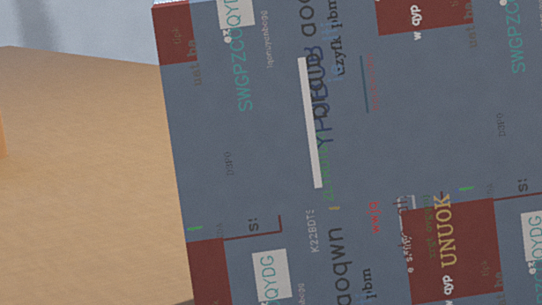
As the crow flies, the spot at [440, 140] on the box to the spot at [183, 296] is 98mm.
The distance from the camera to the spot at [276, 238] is 326mm.
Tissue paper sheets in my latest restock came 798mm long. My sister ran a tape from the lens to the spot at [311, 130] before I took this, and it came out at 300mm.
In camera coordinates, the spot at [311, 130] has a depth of 300mm.
